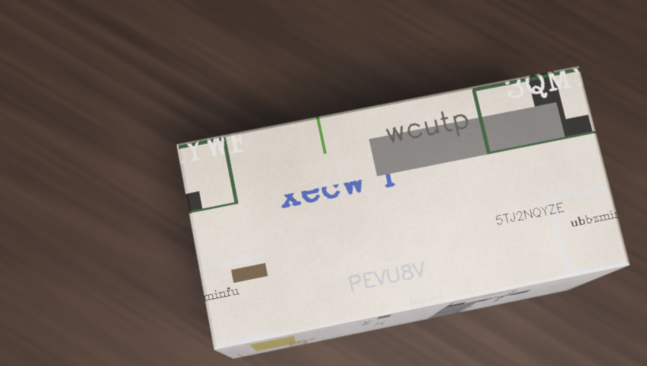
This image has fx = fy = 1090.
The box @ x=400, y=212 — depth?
around 31 centimeters
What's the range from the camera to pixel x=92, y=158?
around 39.2 centimeters
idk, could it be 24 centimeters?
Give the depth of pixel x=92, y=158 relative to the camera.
around 39.2 centimeters
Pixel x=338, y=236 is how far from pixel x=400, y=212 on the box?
around 1.9 centimeters
